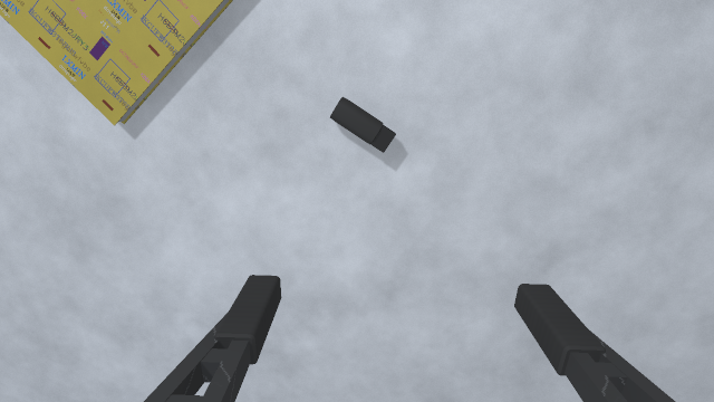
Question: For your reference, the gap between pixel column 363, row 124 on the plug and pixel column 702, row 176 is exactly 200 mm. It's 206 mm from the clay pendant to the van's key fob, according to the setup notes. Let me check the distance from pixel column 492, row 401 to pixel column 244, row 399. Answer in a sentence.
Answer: Measured point to point, pixel column 492, row 401 and pixel column 244, row 399 are 192 mm apart.

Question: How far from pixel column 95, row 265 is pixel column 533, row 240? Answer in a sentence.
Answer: The Euclidean distance from pixel column 533, row 240 to pixel column 95, row 265 measures 298 mm.

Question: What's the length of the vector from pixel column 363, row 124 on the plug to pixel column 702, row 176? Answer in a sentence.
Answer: The straight-line distance between pixel column 363, row 124 on the plug and pixel column 702, row 176 is 200 mm.

